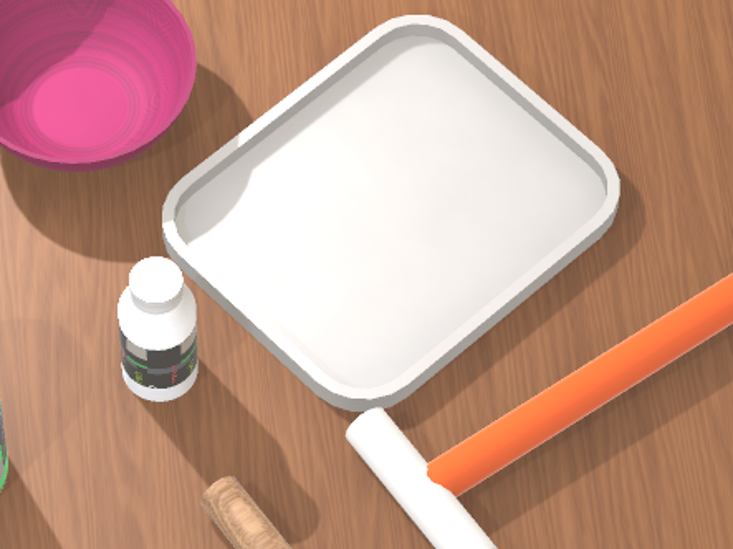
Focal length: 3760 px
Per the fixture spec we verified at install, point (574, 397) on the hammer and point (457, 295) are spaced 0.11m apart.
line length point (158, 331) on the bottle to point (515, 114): 0.31m.
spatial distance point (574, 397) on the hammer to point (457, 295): 0.11m.
